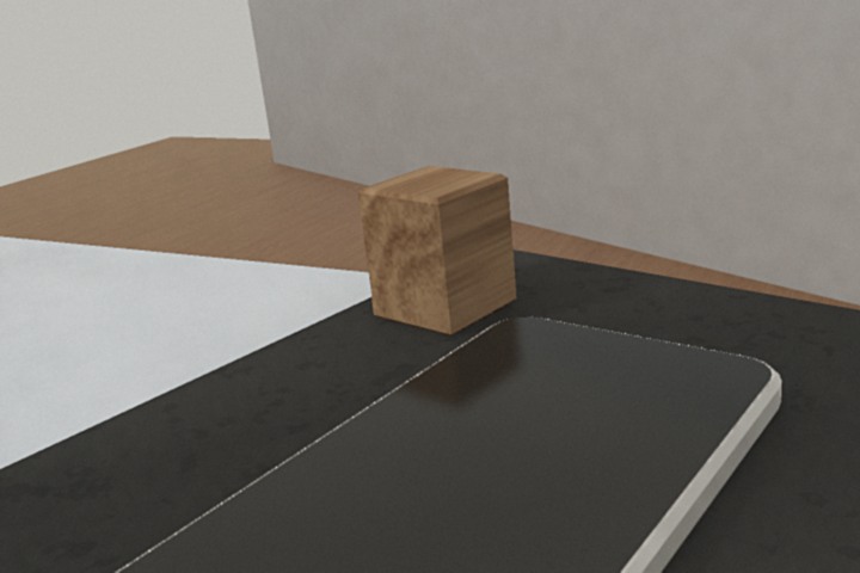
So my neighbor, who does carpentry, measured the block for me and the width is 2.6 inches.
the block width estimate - 2.6 inches
